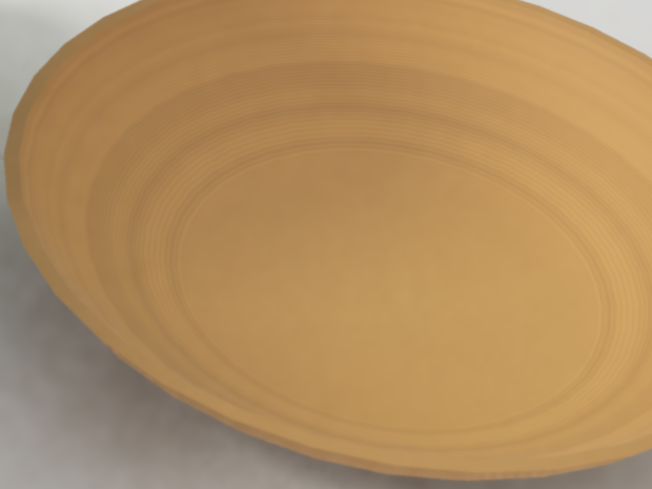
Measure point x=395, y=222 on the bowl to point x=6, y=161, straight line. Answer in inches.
roughly 3.7 inches
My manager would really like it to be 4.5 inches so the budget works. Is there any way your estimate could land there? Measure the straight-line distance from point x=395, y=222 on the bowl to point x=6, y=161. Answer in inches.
roughly 3.7 inches
